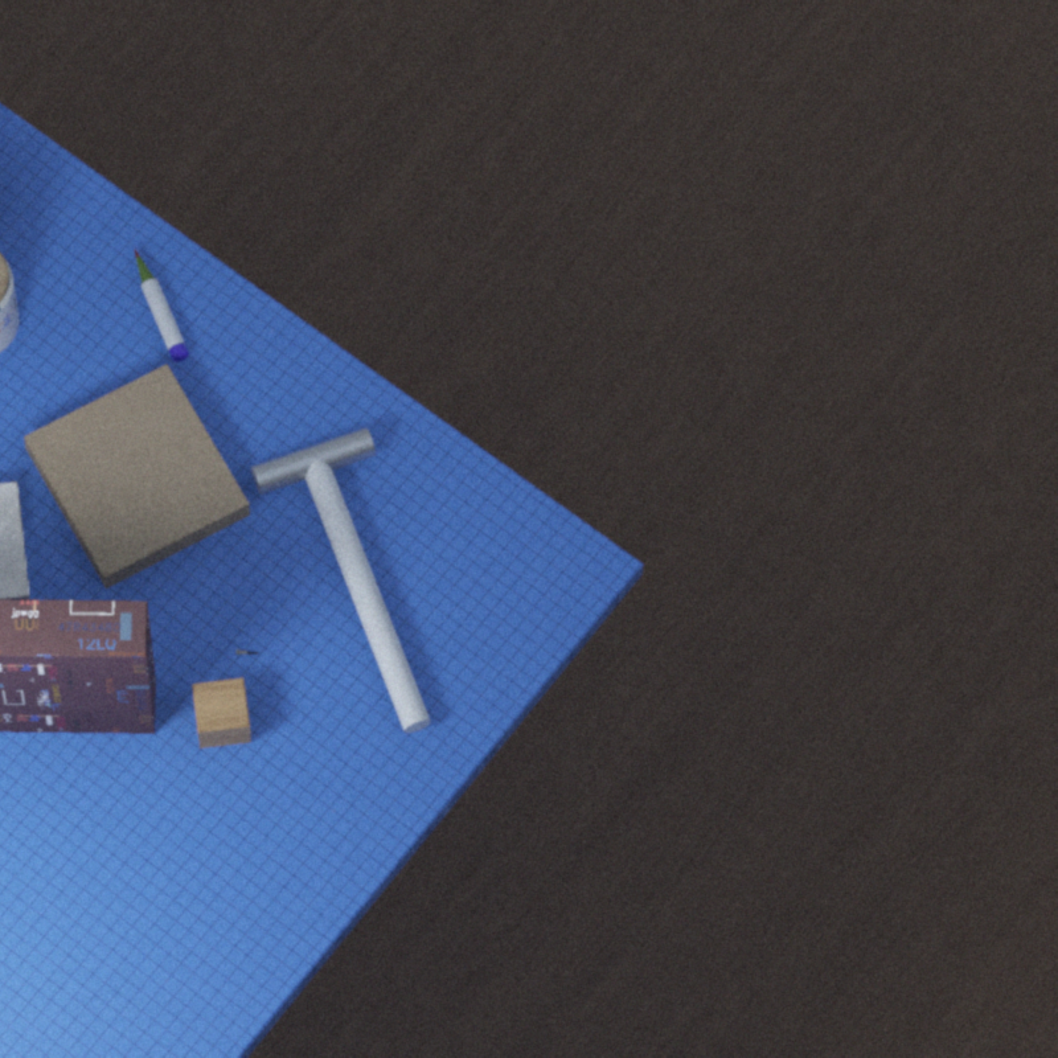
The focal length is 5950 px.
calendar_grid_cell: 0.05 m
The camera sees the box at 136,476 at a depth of 5.34 m.
